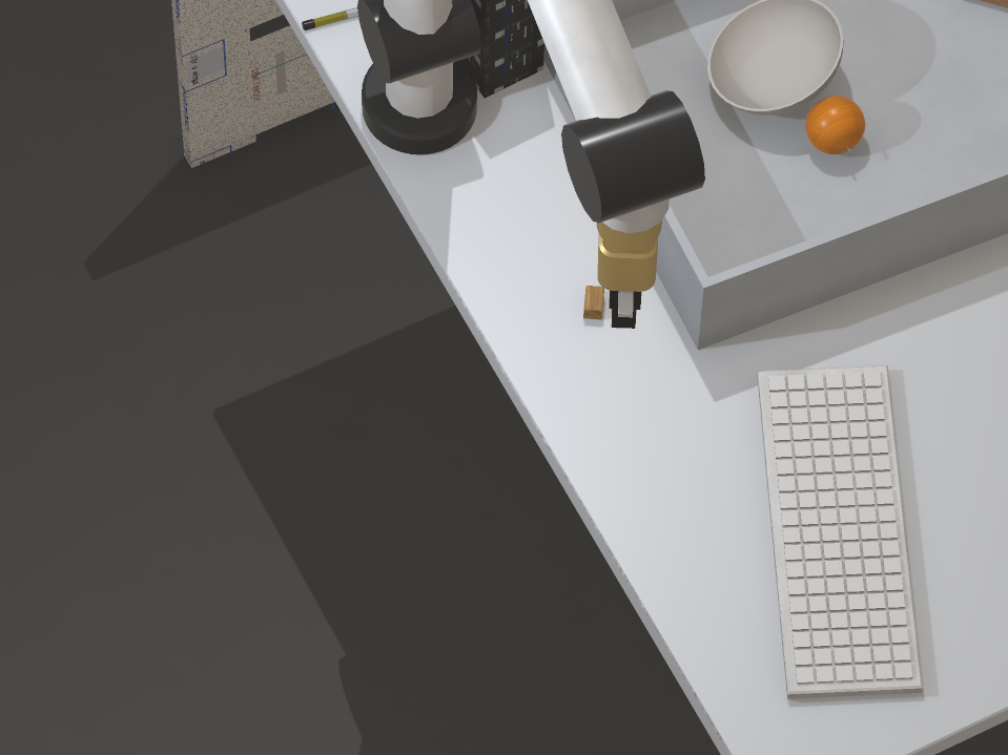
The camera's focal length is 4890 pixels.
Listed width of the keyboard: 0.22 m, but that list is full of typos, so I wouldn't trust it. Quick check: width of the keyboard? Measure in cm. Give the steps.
Distance ≈ 476.1 cm
Endpoints: (773, 538), (904, 525)
Apparent size = √((904 − 773)² + (538 − 525)²) = 132 px
Actual size = distance × apparent size / focal length = 476.1 × 132 / 4890 = 12.9 cm
